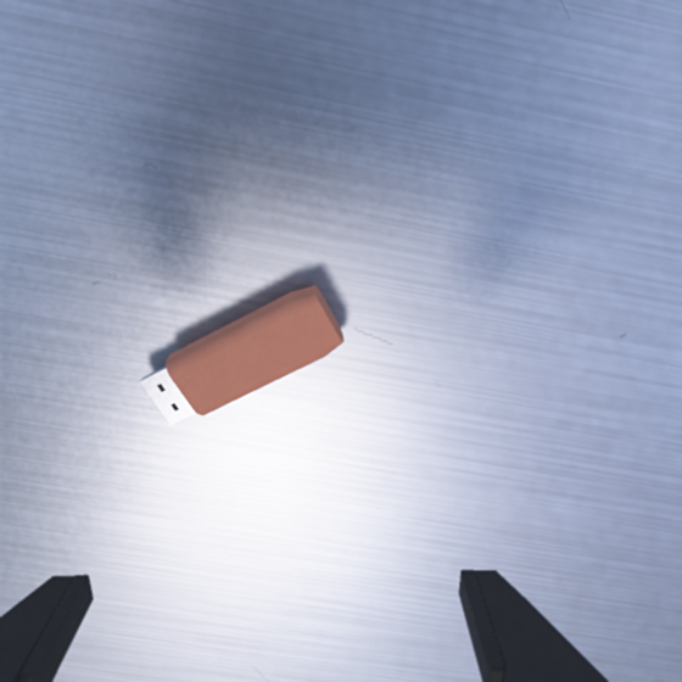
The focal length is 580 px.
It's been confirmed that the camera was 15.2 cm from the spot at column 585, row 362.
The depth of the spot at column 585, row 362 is 15.2 cm.
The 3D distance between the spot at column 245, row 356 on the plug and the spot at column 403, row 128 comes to 6.4 cm.
